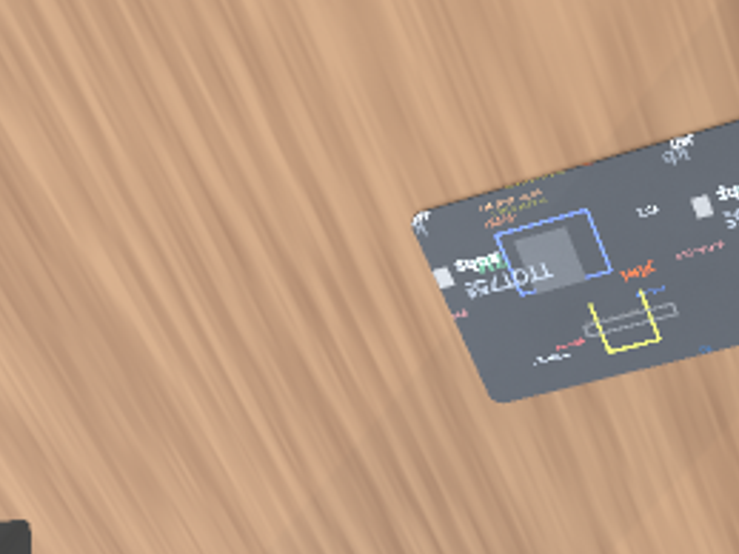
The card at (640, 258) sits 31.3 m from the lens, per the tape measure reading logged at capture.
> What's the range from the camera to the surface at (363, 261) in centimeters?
About 32.5 centimetres
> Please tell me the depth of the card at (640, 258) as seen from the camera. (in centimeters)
Roughly 31.3 centimetres. The 31.3 m figure must have the wrong number or unit.
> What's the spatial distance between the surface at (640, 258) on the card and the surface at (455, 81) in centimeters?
About 5.7 centimetres
